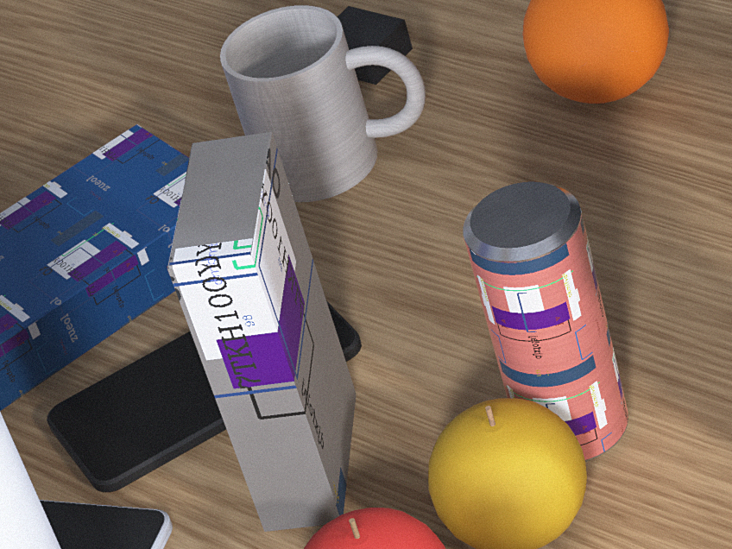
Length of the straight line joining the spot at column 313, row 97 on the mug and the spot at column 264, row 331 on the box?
25.8 cm
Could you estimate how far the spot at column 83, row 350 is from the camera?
135.2 cm
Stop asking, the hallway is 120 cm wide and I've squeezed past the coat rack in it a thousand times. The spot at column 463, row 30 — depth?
149.7 cm
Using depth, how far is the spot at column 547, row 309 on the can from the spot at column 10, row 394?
32.7 cm
